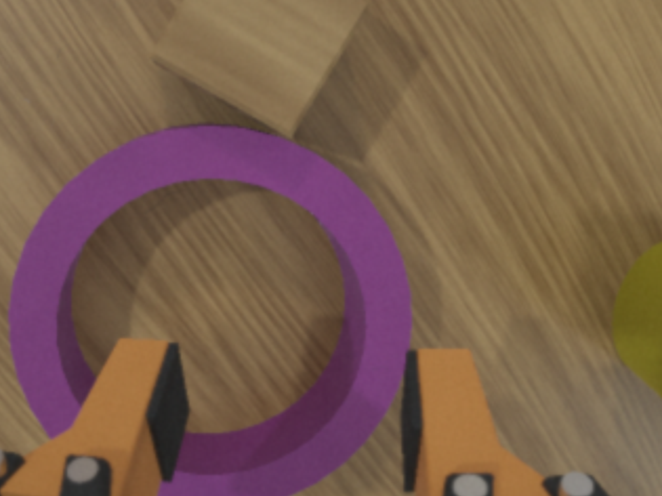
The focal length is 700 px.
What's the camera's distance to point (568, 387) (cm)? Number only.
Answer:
21.7
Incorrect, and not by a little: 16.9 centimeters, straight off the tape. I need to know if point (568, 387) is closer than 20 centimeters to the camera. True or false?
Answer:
true
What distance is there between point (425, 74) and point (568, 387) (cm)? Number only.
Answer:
8.7
